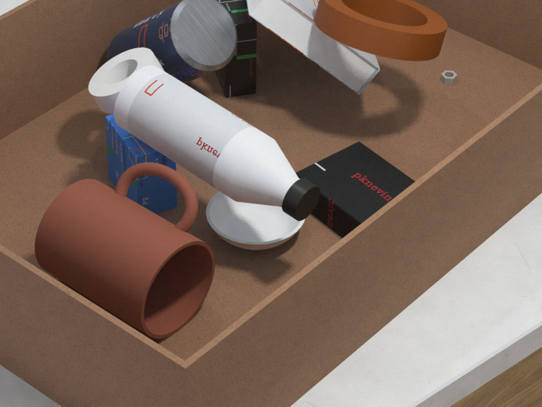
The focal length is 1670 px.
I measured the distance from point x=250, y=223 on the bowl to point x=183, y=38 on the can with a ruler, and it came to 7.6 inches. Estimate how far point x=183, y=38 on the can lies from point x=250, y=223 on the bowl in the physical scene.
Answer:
It's 7.6 inches, as stated.
